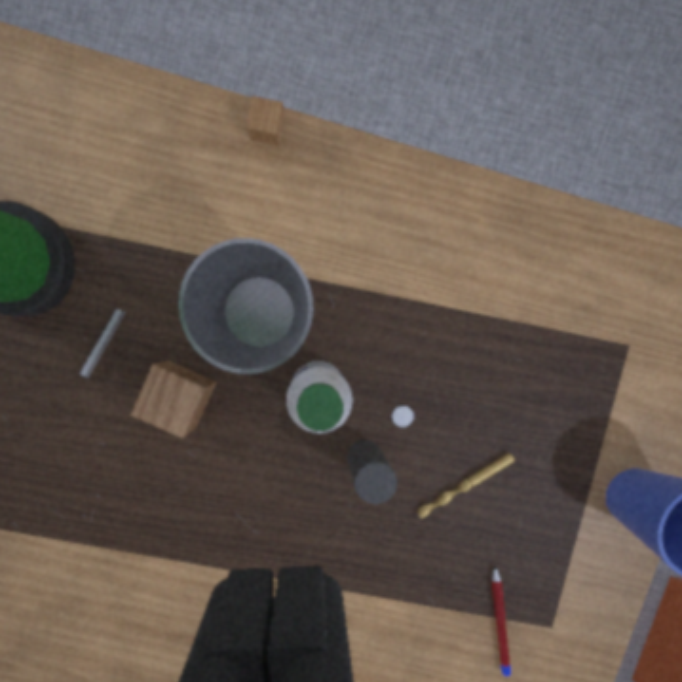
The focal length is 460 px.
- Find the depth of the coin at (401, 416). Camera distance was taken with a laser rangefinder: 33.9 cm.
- 33.9 cm
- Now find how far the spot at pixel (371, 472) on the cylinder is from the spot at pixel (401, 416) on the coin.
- ~7.1 cm
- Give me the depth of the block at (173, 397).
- ~29.4 cm
